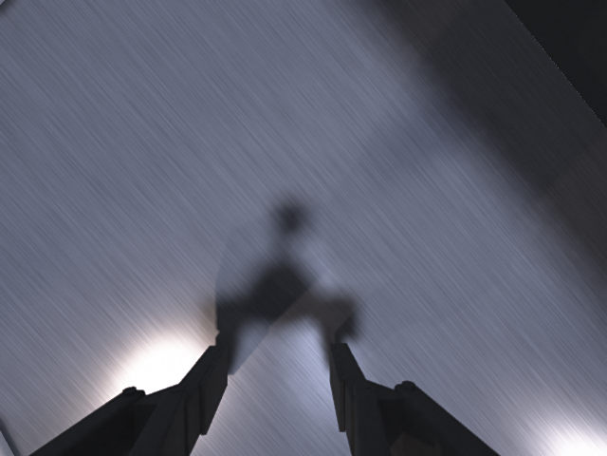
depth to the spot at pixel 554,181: 0.167 m
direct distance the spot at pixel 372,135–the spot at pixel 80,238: 0.148 m
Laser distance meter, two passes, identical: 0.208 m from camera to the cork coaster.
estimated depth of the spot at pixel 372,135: 0.163 m
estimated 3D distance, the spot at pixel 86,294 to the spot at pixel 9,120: 0.089 m
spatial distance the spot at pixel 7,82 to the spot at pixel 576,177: 0.278 m
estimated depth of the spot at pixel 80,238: 0.159 m
